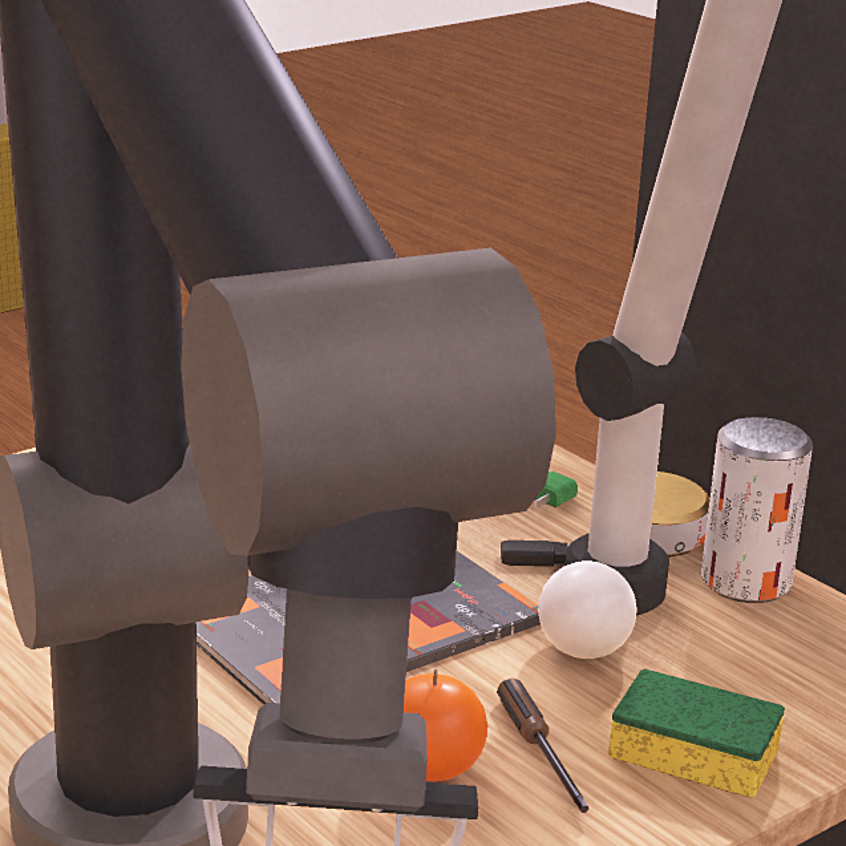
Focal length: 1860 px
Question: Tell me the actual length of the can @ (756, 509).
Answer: Around 13.2cm

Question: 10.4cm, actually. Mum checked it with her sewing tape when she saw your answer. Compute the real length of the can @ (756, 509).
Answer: 10.4cm

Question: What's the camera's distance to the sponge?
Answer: Around 89.8cm

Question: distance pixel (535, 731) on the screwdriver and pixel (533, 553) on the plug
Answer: Around 18.5cm

